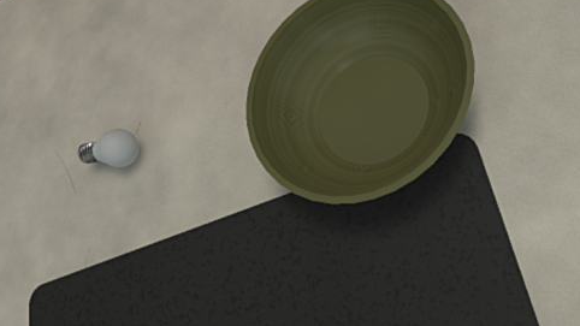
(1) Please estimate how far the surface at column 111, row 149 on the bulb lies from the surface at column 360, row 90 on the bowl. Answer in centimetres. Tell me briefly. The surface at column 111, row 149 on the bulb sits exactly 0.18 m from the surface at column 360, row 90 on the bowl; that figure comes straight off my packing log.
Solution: According to the information above, 18 cm.
